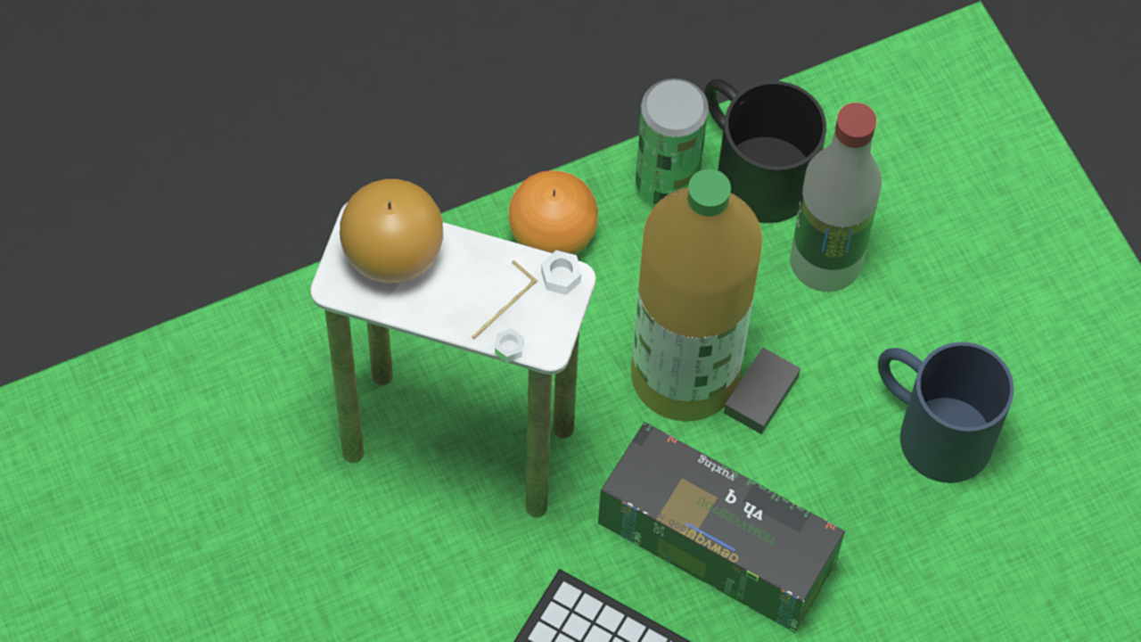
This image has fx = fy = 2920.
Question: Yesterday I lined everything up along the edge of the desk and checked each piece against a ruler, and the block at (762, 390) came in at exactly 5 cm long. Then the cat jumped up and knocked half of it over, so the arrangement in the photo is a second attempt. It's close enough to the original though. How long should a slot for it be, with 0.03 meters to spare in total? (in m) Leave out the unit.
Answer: 0.08

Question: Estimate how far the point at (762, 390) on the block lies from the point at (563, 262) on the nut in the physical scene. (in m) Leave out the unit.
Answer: 0.25

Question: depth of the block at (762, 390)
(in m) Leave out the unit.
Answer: 1.83

